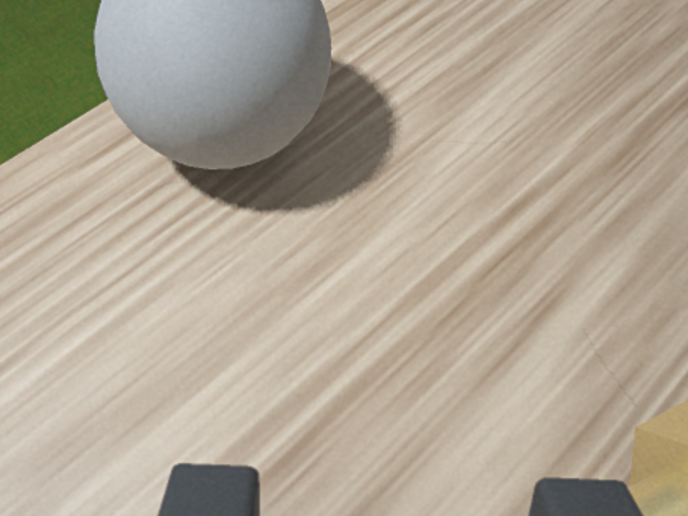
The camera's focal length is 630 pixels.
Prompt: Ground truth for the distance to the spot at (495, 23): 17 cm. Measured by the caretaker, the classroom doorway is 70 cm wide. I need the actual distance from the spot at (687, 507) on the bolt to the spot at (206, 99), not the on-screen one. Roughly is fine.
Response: Approx. 10 cm

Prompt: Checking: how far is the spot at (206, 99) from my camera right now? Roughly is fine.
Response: Approx. 11 cm

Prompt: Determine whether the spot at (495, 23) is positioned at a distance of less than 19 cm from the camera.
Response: Yes

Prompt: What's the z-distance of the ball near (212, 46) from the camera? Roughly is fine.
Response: Approx. 11 cm

